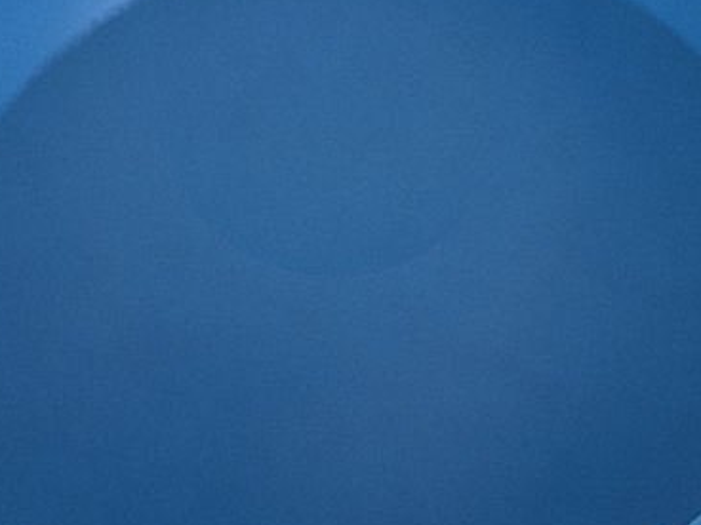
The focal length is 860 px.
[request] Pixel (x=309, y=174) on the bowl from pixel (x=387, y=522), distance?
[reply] 8 cm
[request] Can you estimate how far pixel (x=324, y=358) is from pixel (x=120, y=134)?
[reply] 7 cm
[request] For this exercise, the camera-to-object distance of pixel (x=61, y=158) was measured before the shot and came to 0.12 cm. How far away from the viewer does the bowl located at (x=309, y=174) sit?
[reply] 19 cm
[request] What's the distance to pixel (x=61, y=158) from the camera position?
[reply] It looks closer to 18 cm, so I'd double-check that 0.12 cm.
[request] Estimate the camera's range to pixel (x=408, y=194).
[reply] 19 cm
